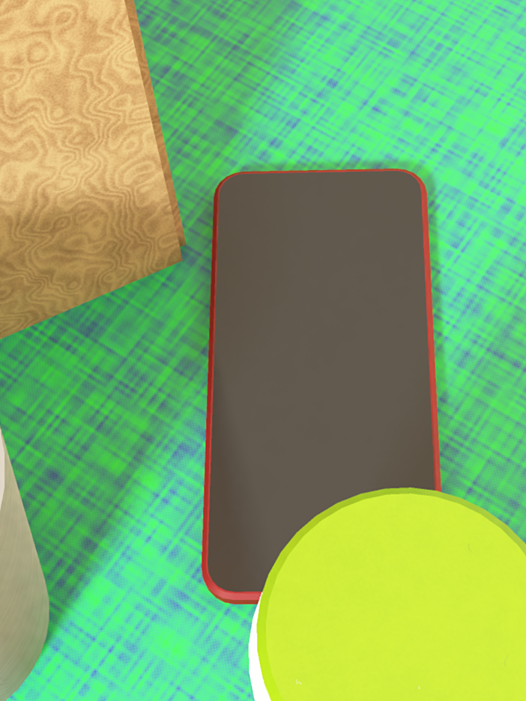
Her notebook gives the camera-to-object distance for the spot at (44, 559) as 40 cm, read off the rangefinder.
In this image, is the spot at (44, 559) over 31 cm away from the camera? Yes.
